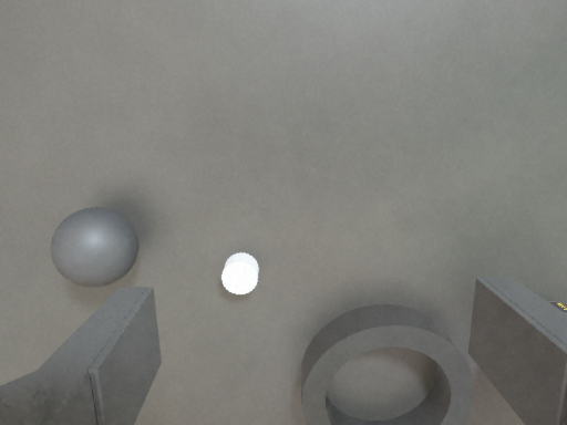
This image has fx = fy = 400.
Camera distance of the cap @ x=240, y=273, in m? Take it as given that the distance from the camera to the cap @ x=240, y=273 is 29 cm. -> 0.29 m
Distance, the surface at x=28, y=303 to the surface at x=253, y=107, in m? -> 0.232 m
